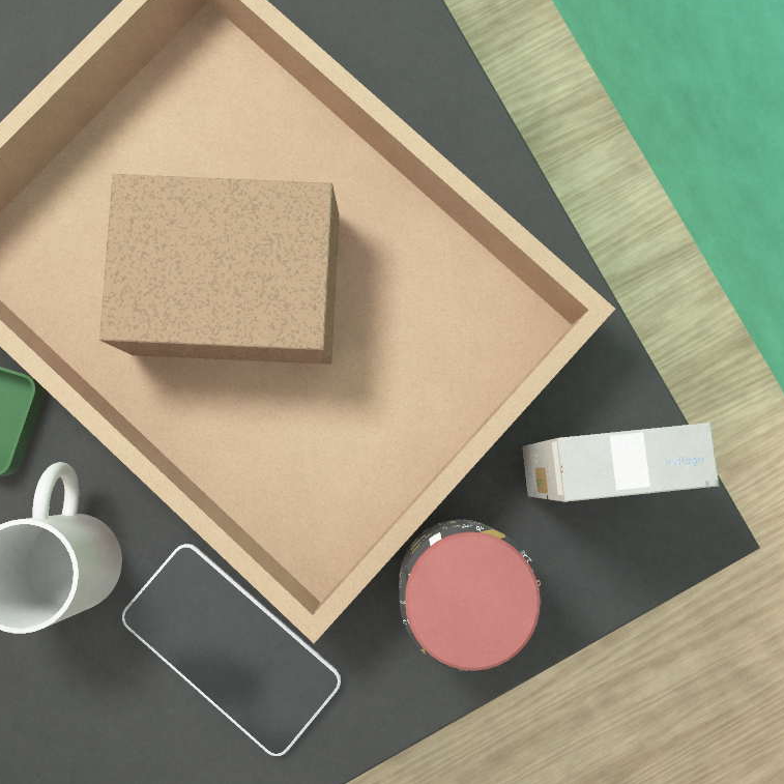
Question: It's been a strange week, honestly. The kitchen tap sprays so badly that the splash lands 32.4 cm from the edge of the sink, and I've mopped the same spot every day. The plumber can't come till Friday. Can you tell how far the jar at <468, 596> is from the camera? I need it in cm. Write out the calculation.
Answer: Actual size ~ 8.7 cm
Opposite edges: (399, 594), (541, 594)
Size in the image = 541 - 399 = 142 px
Focal length ~ 1060 px
Depth = focal length * actual size / size in the image = 1060 * 8.7 / 142 = 64.9 cm
